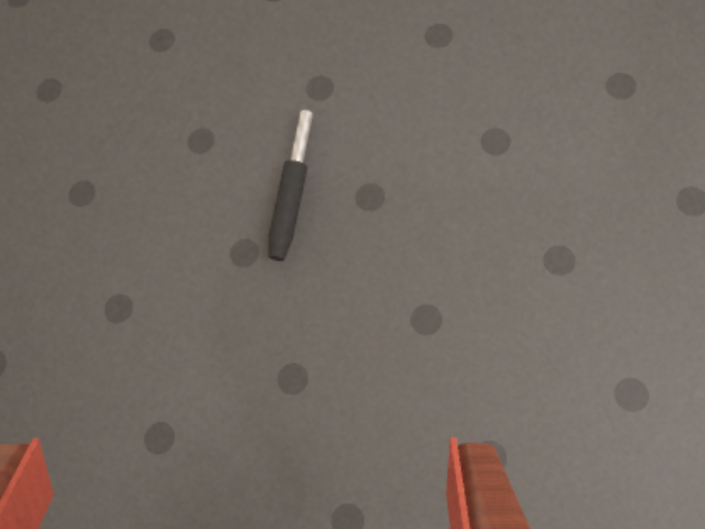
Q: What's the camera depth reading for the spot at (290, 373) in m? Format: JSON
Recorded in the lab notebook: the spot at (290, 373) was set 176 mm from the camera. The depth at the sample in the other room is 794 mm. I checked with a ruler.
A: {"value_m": 0.176}
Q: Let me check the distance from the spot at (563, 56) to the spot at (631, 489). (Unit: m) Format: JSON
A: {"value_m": 0.101}
